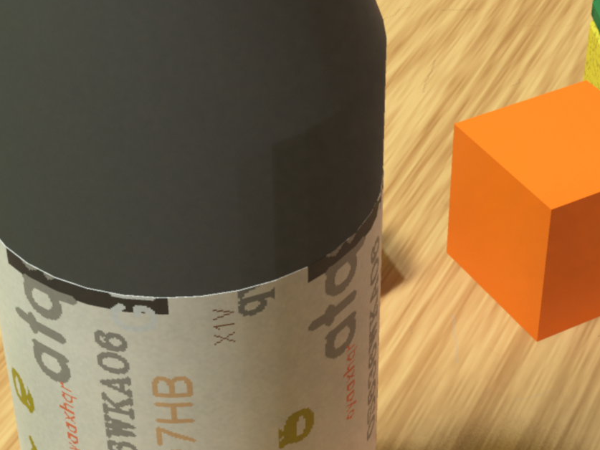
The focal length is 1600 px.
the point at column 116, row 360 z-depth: 22.5 cm.
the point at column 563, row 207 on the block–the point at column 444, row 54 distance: 13.6 cm.
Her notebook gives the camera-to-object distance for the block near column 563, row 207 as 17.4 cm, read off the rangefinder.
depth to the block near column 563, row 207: 17.4 cm.
